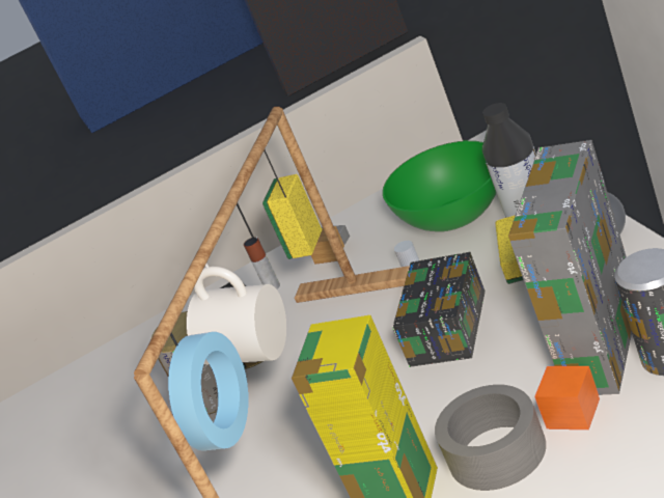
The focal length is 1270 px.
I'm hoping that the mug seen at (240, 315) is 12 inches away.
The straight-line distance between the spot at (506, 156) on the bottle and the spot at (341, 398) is 19.8 inches.
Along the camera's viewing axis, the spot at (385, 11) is 167 inches out.
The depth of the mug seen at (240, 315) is 50.9 inches.
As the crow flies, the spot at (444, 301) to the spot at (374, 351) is 10.2 inches.
